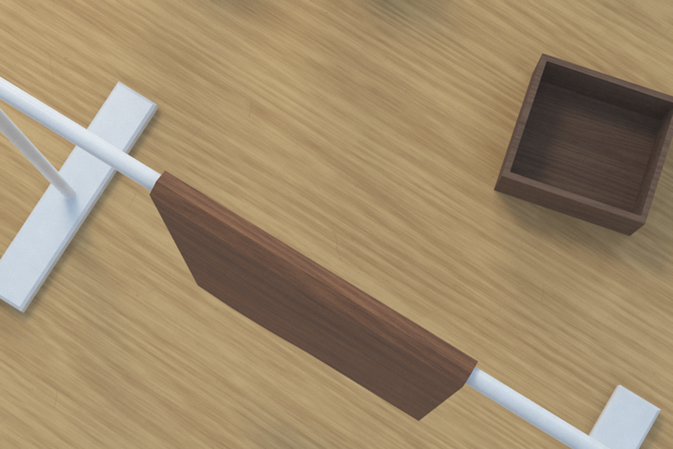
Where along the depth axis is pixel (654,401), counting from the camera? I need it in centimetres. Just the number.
90.3
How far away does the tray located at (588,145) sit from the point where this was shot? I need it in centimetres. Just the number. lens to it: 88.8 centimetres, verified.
88.8
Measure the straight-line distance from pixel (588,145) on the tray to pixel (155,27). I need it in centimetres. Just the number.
28.5
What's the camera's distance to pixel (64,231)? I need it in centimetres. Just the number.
86.9
